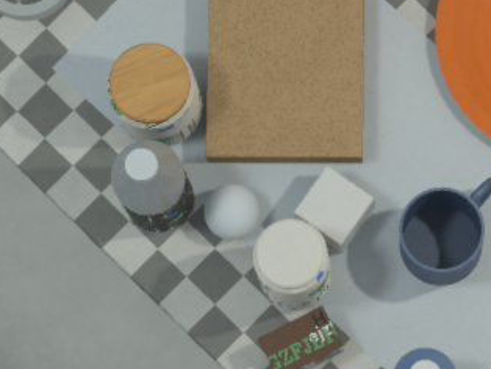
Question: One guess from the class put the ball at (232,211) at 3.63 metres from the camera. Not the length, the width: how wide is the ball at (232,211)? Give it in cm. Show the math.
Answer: Depth ≈ 283.3 cm
Opposite edges: (212, 192), (251, 231)
Apparent size = sqrt((251 - 212)^2 + (231 - 192)^2) = 55 px
Focal length ≈ 2890 px
Physical size = depth * apparent size / focal length = 283.3 * 55 / 2890 = 5.4 cm
